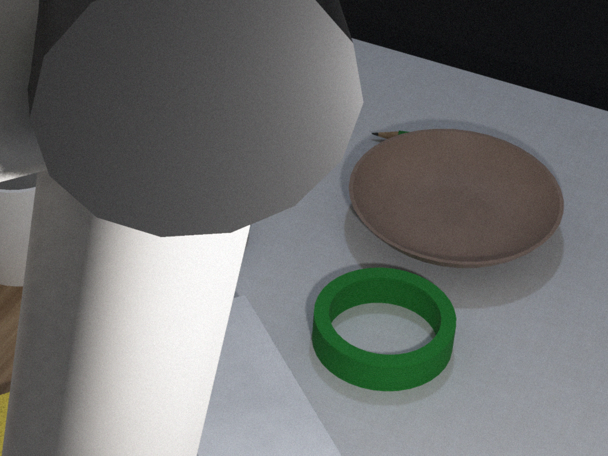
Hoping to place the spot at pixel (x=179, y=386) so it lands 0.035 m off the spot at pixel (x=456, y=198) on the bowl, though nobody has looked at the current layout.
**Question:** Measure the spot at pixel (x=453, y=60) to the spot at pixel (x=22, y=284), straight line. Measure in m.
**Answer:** 0.583

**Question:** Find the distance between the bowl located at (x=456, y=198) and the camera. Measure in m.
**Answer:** 1.251

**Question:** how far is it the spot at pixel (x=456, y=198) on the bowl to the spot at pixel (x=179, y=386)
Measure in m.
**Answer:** 0.623

